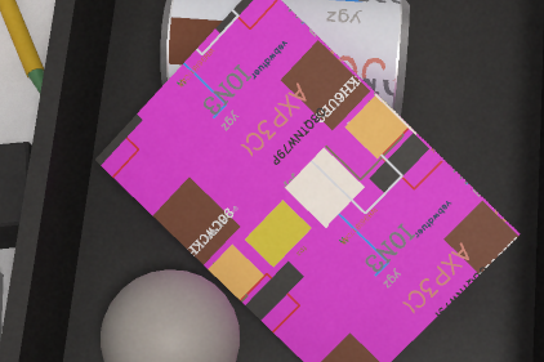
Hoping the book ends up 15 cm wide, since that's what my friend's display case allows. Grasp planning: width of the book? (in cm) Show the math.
Distance from the camera ≈ 50.7 cm
Edge pixels: (220, 280), (389, 107)
Span in the image = √((389 − 220)² + (280 − 107)²) = 242 px
Focal length ≈ 1050 px
Physical span = distance from the camera × span in the image ÷ focal length = 50.7 × 242 ÷ 1050 = 11.7 cm
